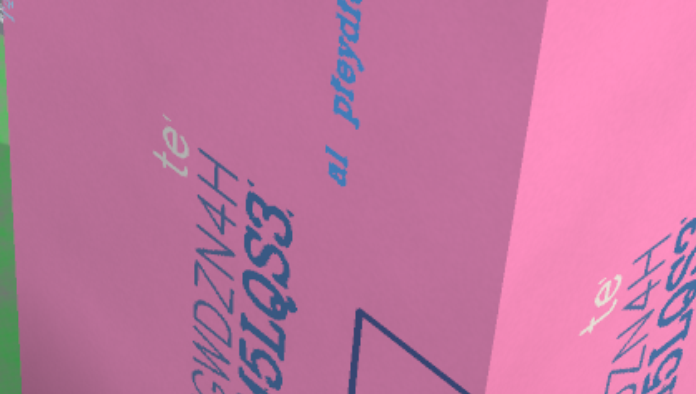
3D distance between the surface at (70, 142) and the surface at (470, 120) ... 3.5 inches.
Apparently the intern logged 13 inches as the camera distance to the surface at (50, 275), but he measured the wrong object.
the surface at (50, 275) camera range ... 14.2 inches.
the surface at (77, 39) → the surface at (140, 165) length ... 0.8 inches.
